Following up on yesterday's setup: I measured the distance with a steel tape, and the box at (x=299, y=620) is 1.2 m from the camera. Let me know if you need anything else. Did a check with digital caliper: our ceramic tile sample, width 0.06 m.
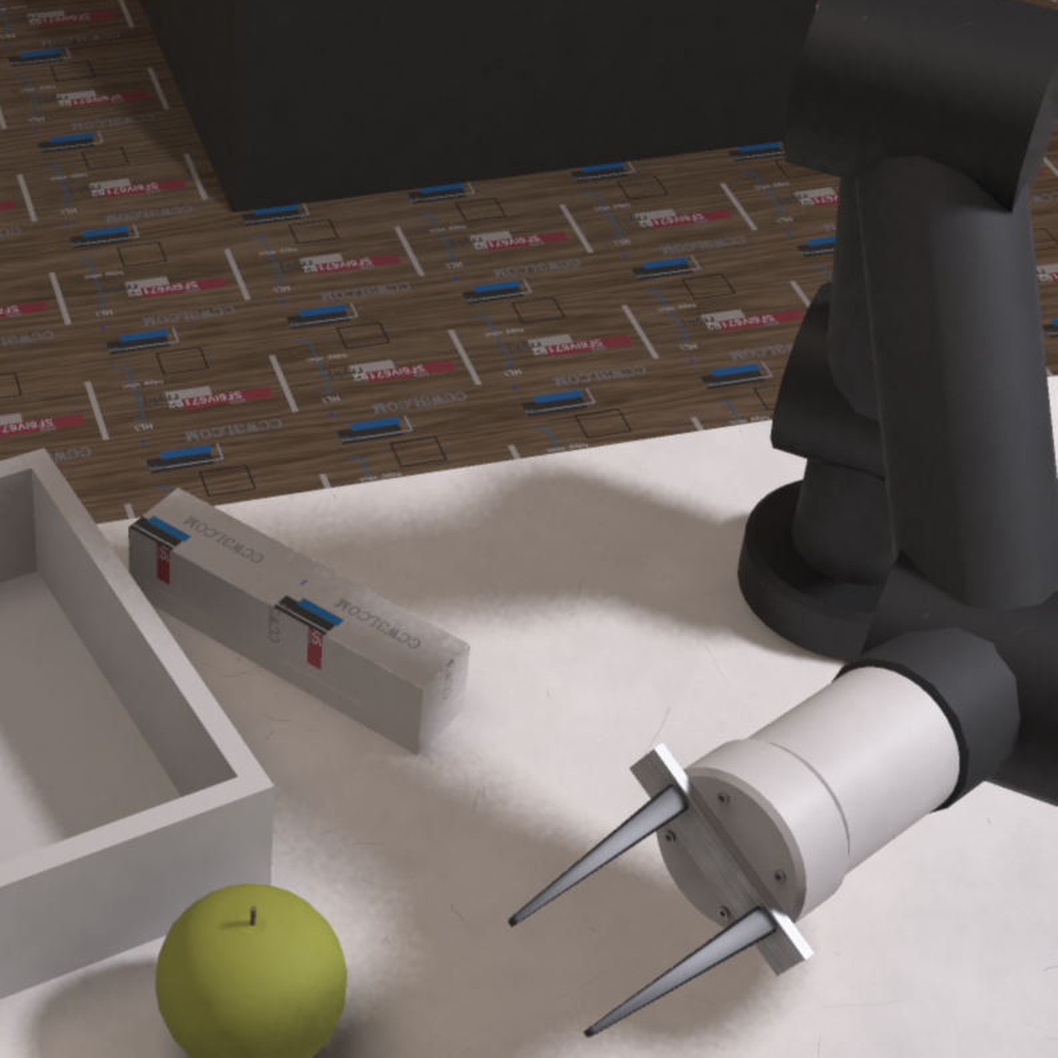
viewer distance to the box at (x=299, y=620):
1.2 m.
